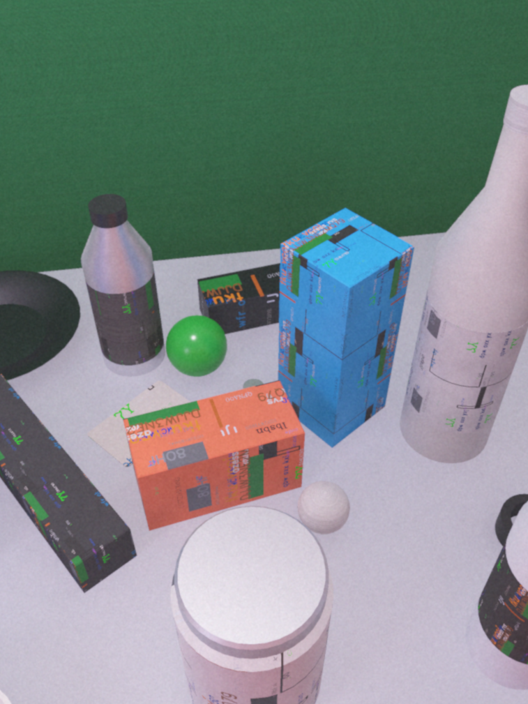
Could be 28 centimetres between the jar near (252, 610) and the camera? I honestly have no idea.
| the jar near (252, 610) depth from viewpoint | 35.4 centimetres |
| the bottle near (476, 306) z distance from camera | 47.1 centimetres |
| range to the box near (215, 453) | 50.9 centimetres |
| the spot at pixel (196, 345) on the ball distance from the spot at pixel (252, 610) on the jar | 30.4 centimetres |
